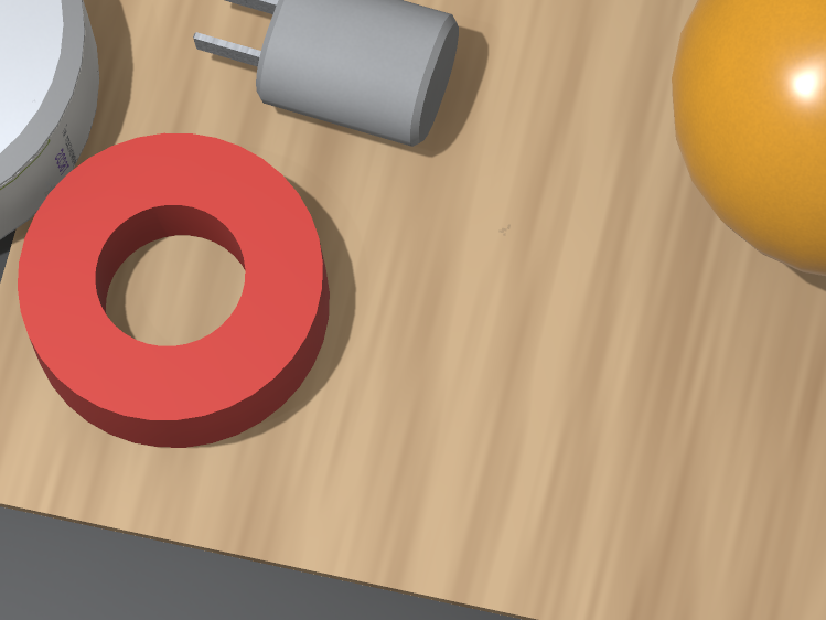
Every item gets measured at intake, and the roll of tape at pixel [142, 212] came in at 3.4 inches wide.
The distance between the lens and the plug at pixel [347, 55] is 56.1 inches.
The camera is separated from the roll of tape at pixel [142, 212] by 55.8 inches.
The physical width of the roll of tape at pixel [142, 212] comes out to 3.4 inches.
